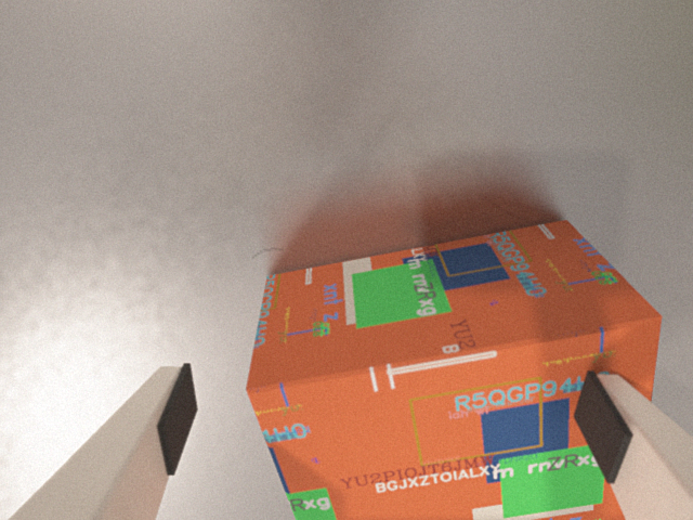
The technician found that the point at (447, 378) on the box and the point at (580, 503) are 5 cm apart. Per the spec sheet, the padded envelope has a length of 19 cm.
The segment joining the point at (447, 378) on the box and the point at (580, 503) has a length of 5 cm.
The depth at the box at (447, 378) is 10 cm.
